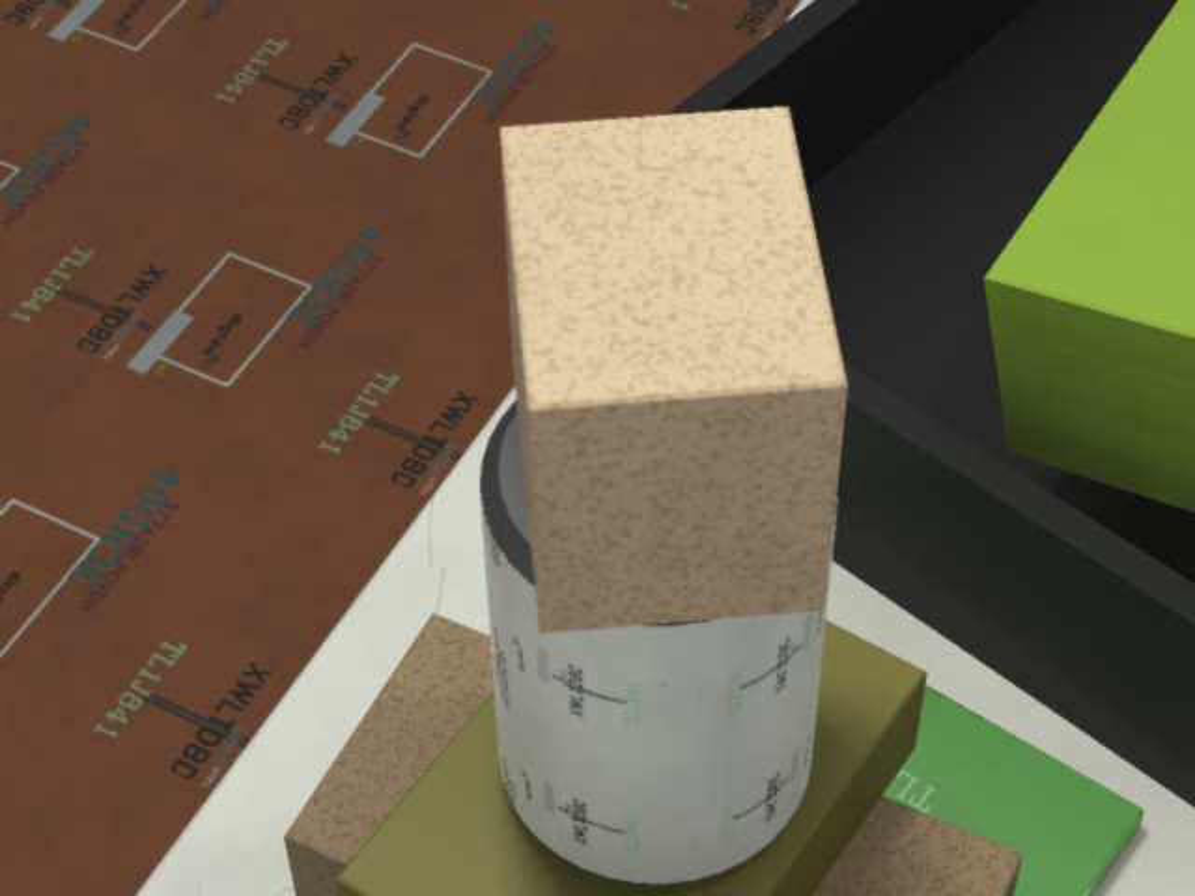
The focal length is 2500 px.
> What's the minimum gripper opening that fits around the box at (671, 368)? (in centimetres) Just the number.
5.8
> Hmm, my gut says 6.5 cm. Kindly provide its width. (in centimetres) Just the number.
5.8
